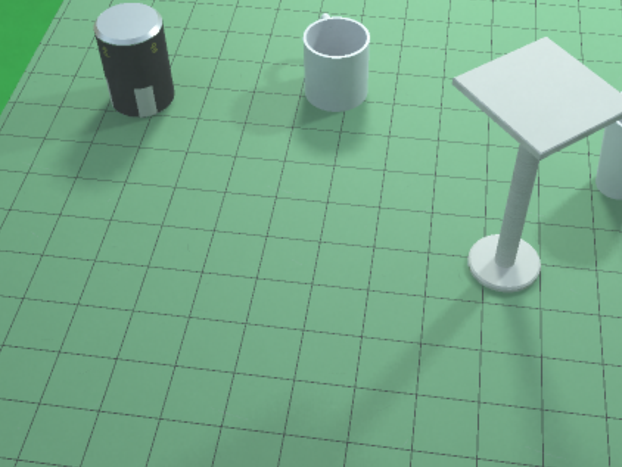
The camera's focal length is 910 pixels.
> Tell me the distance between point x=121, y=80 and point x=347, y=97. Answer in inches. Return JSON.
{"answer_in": 9.9}
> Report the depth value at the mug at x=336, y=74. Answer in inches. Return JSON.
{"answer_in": 39.7}
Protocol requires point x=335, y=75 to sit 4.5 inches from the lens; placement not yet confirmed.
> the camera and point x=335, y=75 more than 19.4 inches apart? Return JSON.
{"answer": true}
